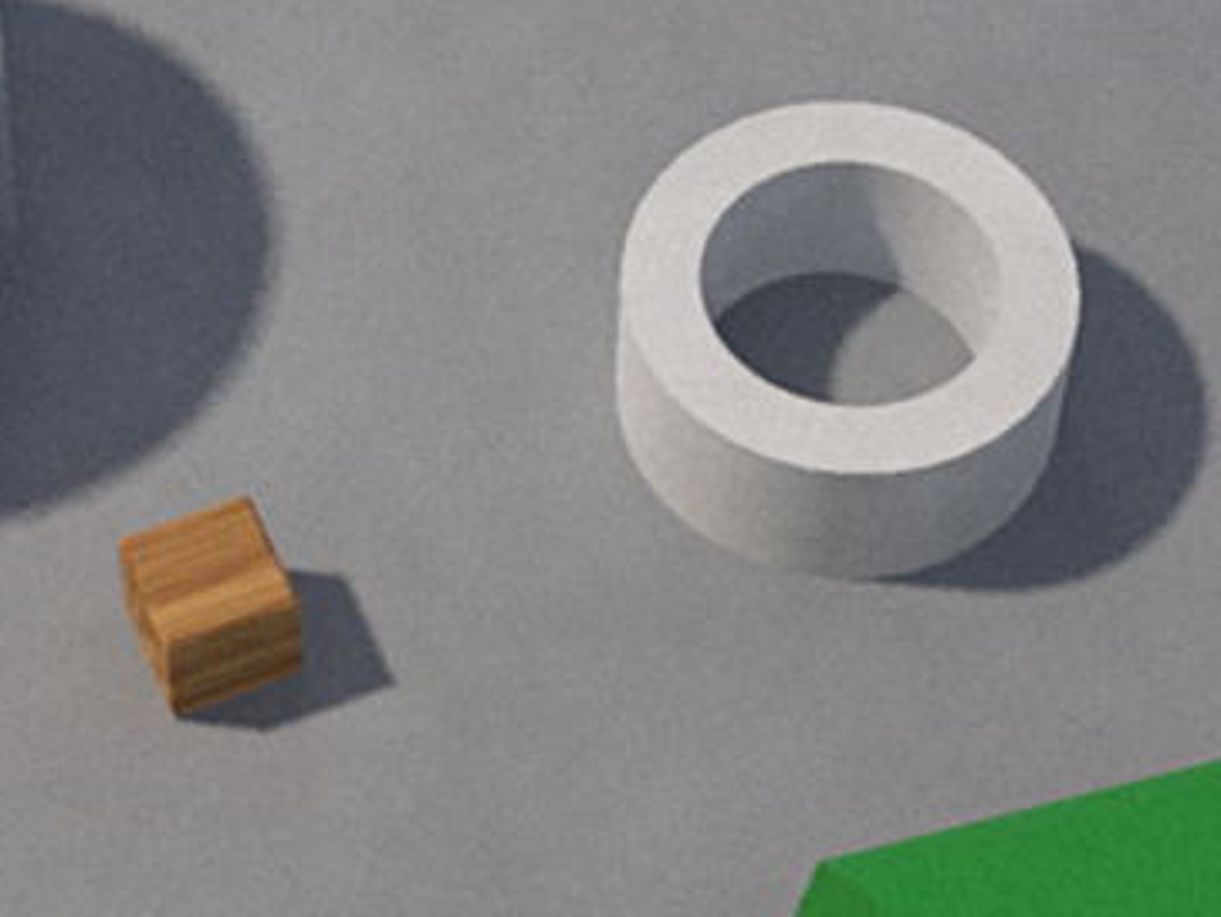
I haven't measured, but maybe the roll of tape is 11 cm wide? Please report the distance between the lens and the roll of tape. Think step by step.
Physical span ≈ 11.1 cm
Opposite edges: (620, 312), (1067, 368)
Span in the image = √((1067 - 620)² + (368 - 312)²) = 450 px
Focal length ≈ 4310 px
Distance from the camera = focal length × physical span / span in the image = 4310 × 11.1 / 450 = 106.3 cm
